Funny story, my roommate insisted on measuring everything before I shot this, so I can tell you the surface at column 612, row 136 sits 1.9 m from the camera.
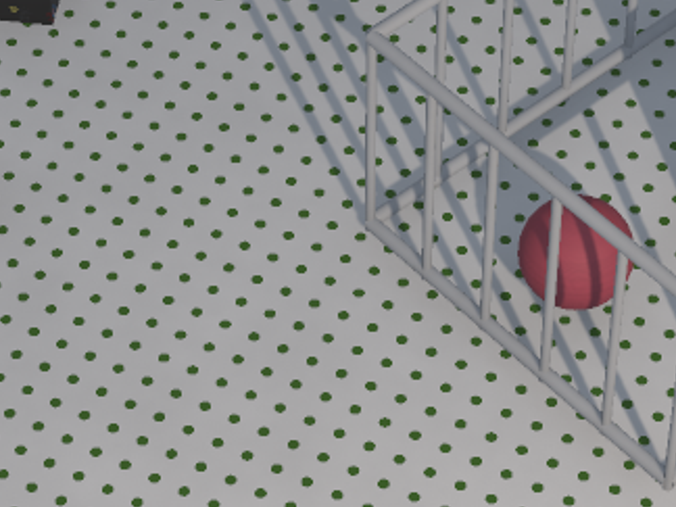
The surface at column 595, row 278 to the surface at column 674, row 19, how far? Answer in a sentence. It comes to 0.24 m.
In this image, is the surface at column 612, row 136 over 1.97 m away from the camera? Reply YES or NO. NO
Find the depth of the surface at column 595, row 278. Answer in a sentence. The camera is 1.78 m from the surface at column 595, row 278.
